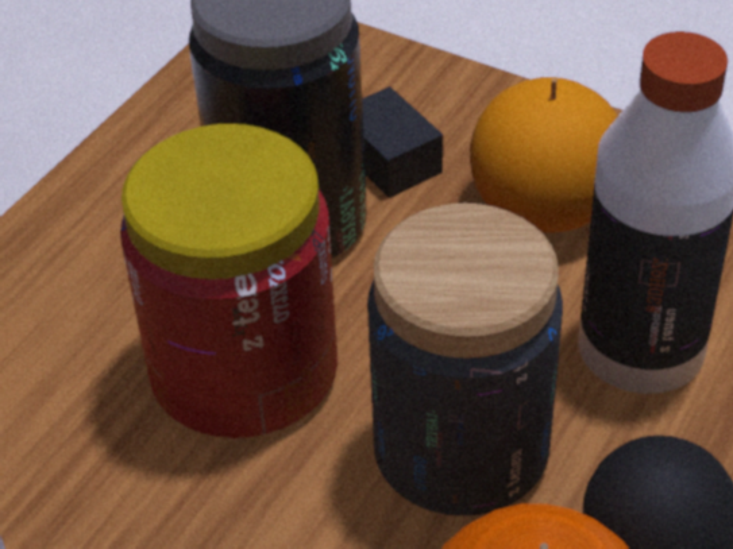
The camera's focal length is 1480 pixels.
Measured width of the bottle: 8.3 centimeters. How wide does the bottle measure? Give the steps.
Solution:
Real span ≈ 8.3 cm (given)
So the width is 8.3 cm.
